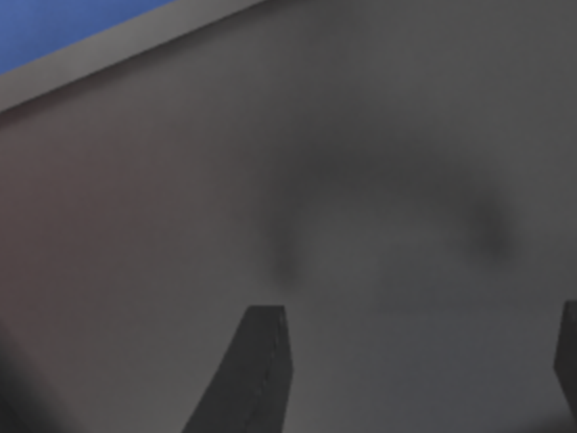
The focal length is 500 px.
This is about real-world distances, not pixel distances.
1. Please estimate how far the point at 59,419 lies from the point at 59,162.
Taking depth into account, the point at 59,419 and the point at 59,162 are 89 mm apart.
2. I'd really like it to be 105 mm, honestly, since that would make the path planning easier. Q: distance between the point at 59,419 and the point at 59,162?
A string stretched from the point at 59,419 to the point at 59,162 would measure 89 mm.
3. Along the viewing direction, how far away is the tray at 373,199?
In camera coordinates, the tray at 373,199 has a depth of 147 mm.
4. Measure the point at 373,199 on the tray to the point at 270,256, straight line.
The point at 373,199 on the tray and the point at 270,256 are 36 mm apart.
